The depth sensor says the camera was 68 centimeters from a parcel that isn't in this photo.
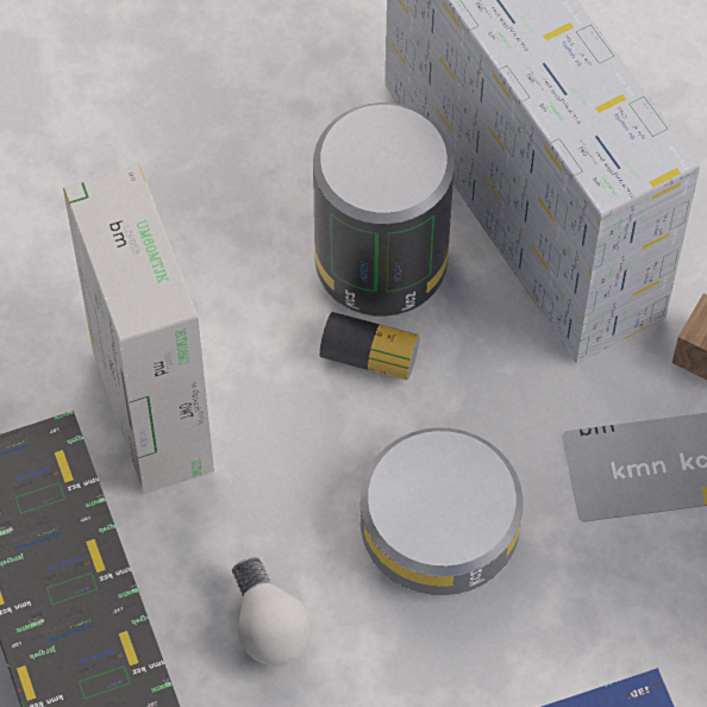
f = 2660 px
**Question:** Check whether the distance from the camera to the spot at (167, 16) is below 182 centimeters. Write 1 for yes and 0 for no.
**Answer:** 1

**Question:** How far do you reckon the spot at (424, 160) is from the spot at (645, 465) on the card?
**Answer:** about 20 centimeters

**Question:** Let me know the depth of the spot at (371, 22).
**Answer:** about 156 centimeters

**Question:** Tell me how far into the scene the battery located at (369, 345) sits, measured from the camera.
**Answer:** about 144 centimeters

